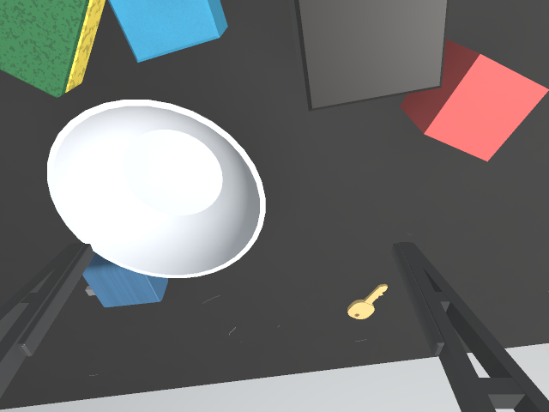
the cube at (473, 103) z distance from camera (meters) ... 0.153
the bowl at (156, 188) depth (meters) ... 0.218
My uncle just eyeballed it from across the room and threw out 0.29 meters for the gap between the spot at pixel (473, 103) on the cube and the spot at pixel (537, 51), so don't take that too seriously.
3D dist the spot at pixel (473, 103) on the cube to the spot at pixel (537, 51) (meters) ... 0.061
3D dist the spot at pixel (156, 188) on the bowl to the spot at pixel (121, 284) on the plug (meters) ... 0.075
